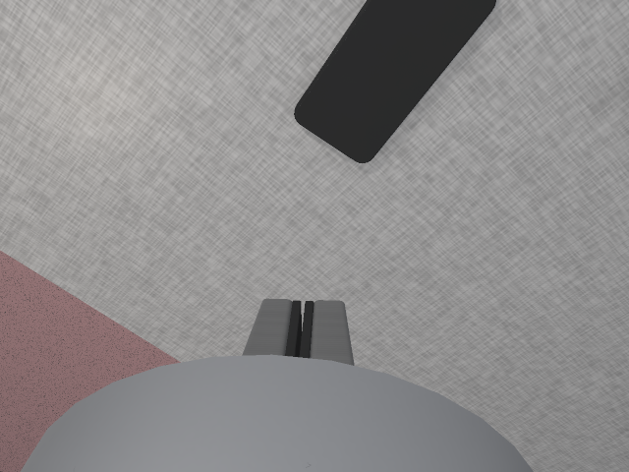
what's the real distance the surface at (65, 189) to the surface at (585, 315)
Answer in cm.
47.7 centimeters.
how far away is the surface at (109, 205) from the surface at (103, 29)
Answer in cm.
14.3 centimeters.
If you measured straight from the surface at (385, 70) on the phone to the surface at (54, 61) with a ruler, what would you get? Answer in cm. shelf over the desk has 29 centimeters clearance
24 centimeters.
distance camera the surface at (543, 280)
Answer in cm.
45.2 centimeters.
